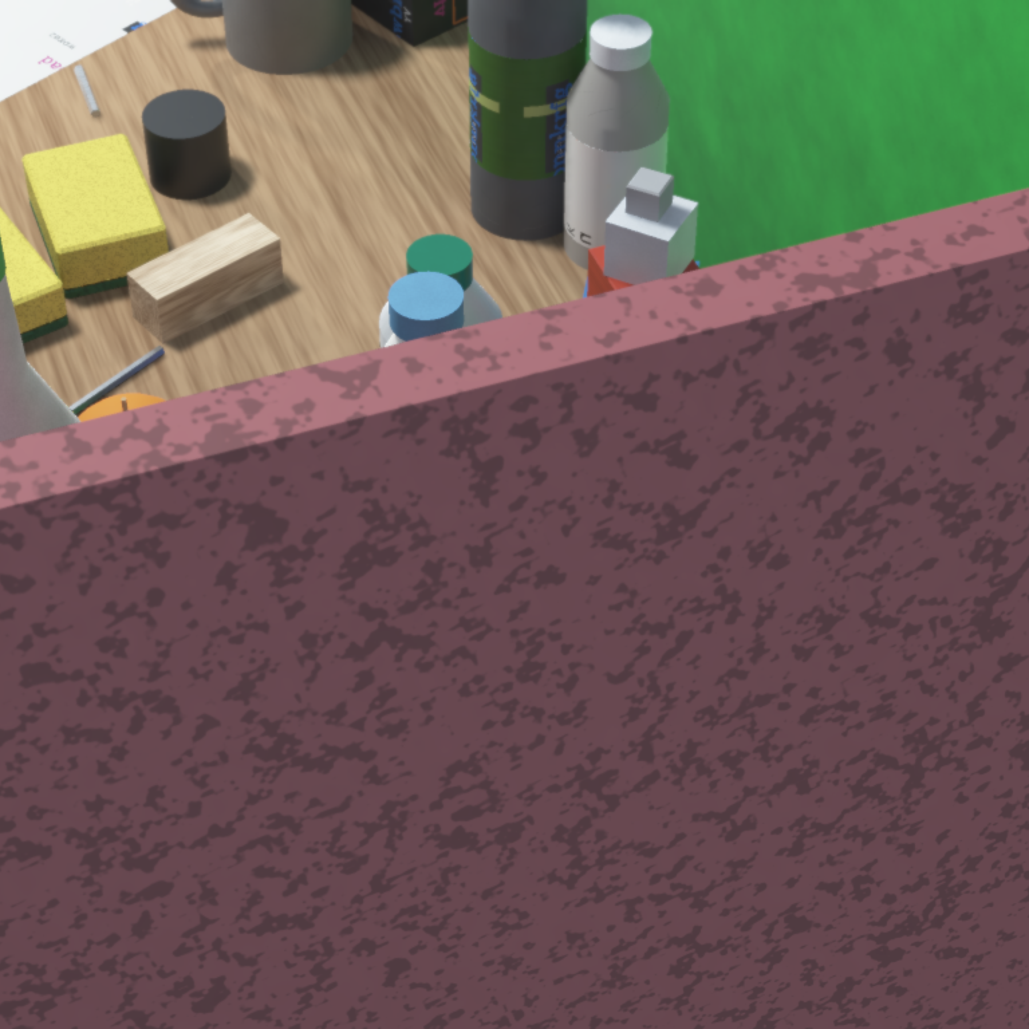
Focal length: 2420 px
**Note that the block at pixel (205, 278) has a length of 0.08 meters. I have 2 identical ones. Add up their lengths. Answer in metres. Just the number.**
0.16

